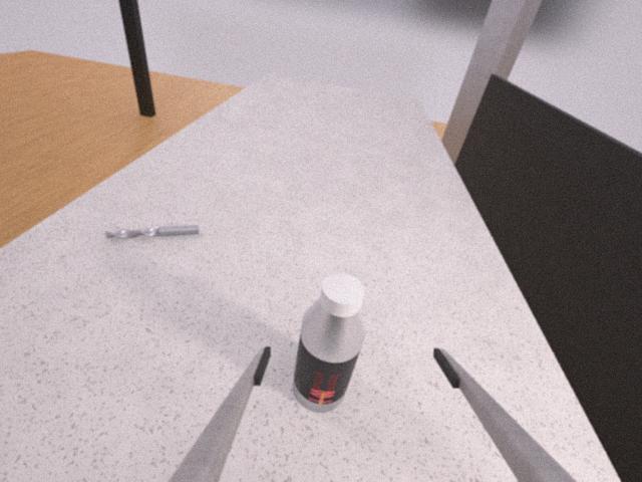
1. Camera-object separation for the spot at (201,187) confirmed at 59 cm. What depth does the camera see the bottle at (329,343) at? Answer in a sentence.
That's 24.2 cm.
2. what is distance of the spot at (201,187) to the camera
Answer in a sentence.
It's 59 cm.
